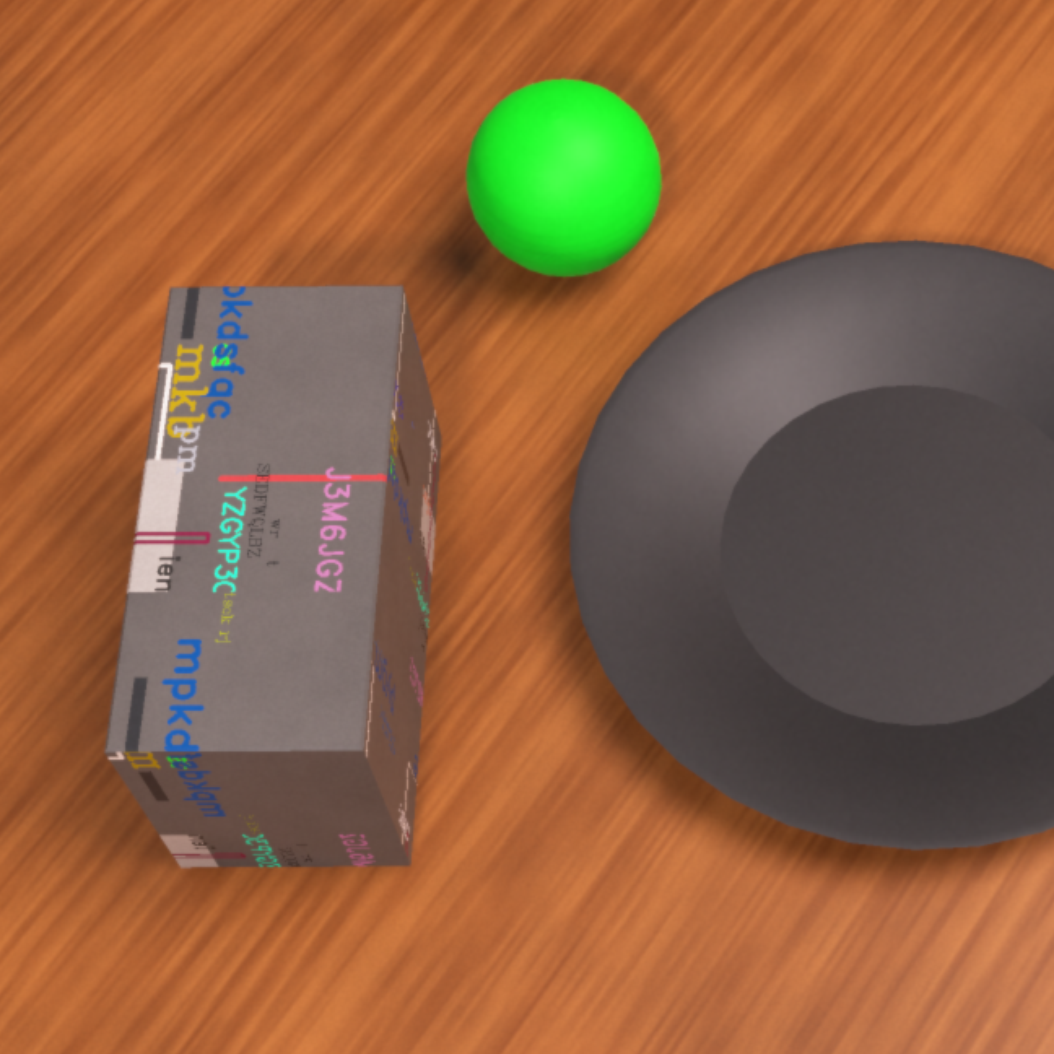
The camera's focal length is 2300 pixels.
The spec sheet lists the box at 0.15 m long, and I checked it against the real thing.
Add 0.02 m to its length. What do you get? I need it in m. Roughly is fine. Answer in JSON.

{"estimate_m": 0.17}

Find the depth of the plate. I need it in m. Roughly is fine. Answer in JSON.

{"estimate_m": 0.64}

